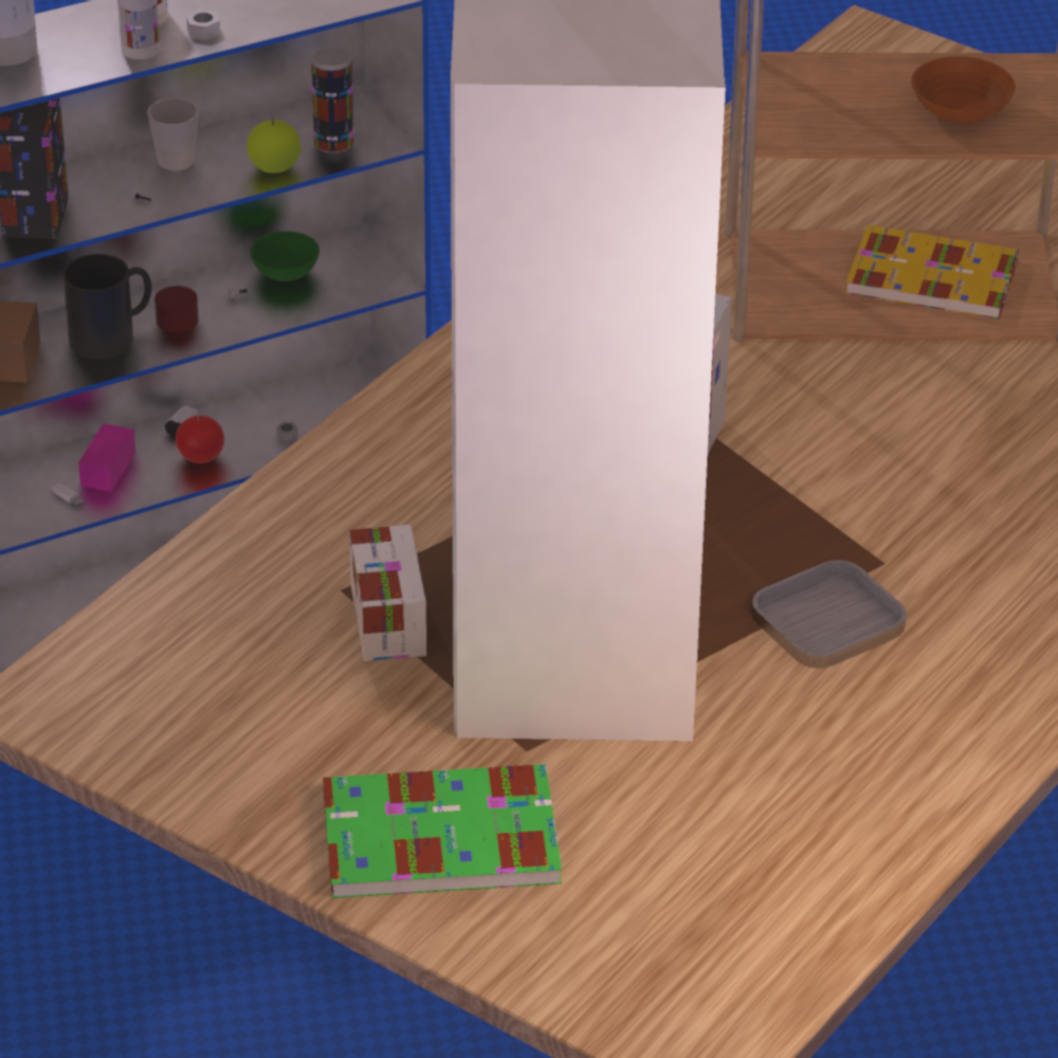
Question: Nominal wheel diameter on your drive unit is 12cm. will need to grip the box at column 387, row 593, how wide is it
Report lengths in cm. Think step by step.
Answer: Distance from the camera: about 370.9 cm
Edges: (353, 596), (423, 588)
Span in the image = sqrt((423 - 353)^2 + (596 - 588)^2) = 70 px
Focal length: about 3710 px
Real span = distance from the camera * span in the image / focal length = 370.9 * 70 / 3710 = 7.0 cm
